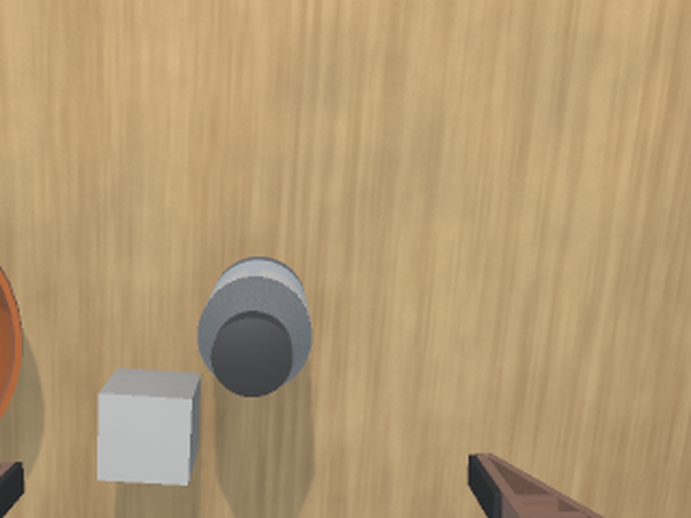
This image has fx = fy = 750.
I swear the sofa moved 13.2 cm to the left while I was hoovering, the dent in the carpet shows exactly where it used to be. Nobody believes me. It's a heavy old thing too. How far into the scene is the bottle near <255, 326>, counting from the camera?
27 cm
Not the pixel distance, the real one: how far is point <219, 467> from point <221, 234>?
12.3 cm
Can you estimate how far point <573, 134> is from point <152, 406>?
24 cm
